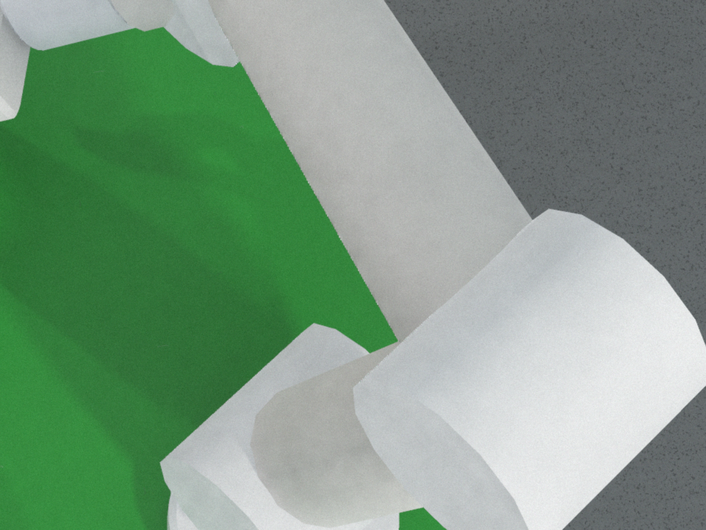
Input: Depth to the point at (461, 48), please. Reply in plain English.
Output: Maybe 95.8 in.
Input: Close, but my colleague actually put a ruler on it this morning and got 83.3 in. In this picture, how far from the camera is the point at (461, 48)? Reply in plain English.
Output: The depth is 83.3 in.
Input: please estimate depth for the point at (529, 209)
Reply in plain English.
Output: The depth is 81.3 in.
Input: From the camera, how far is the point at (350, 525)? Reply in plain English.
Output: That's 43.1 in.
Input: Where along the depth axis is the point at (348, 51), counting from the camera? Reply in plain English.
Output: It's 38.5 in away.
